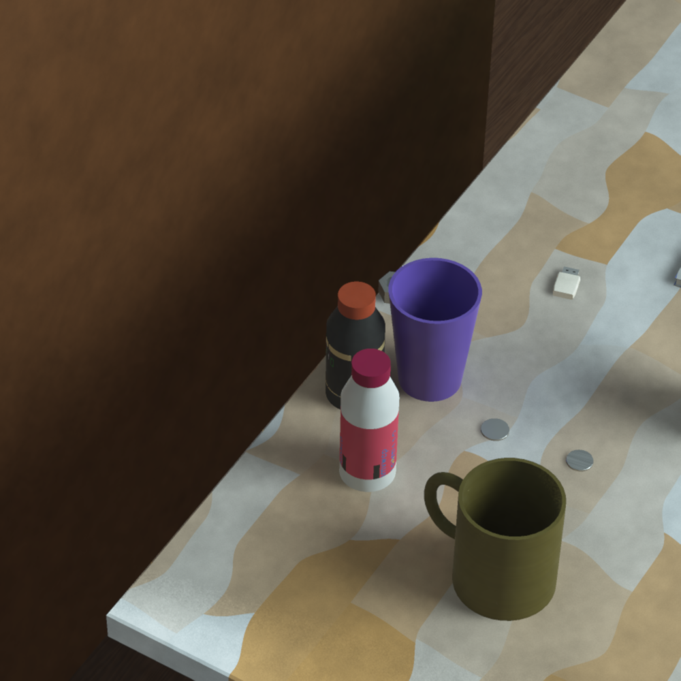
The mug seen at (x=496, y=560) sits 186 cm from the camera.
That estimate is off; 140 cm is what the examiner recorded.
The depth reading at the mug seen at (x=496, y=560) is 140 cm.
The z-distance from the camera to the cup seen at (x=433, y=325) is 150 cm.
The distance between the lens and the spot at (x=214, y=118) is 184 cm.
